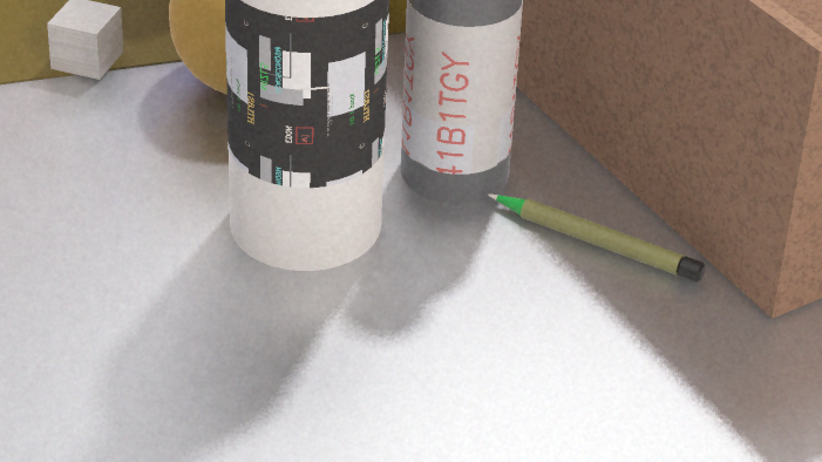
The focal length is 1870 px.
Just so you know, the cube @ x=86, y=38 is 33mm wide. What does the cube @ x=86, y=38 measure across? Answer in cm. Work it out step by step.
Real size = 3.3 cm (as stated)
No estimate is needed, so the answer is 3.3 cm.
